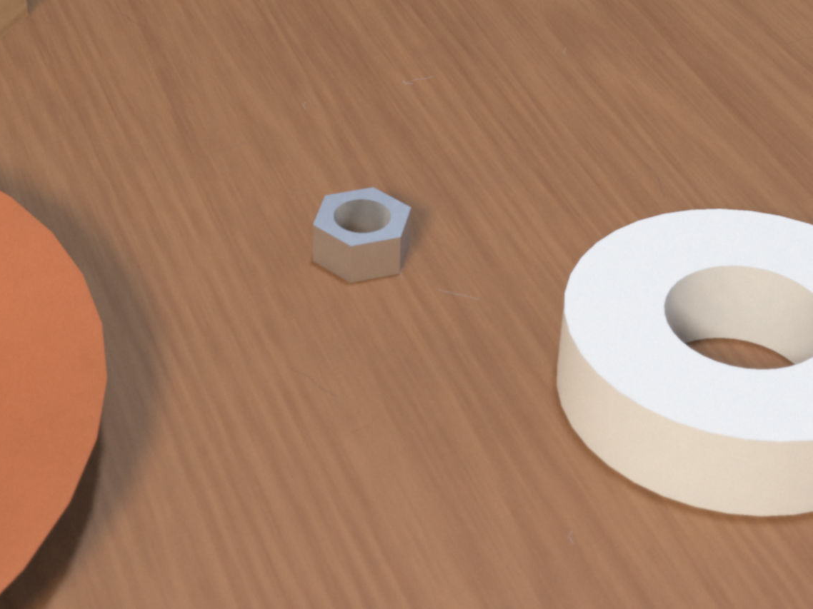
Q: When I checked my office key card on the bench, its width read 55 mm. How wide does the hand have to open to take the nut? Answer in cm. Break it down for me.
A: Depth ≈ 36.9 cm
Endpoints: (313, 234), (409, 234)
Size in pixels = 409 - 313 = 96 px
Focal length ≈ 1710 px
Actual size = depth · size in pixels / focal length = 36.9 · 96 / 1710 = 2.1 cm
